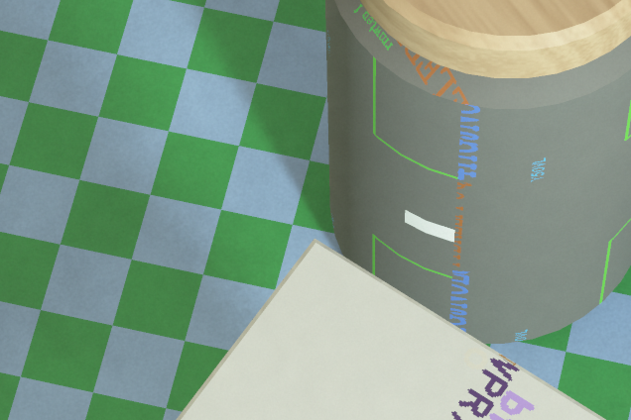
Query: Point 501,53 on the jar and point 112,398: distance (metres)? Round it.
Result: 0.16 m
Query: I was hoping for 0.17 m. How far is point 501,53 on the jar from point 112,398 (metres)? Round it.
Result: 0.16 m
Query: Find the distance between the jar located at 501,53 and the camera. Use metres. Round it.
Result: 0.62 m
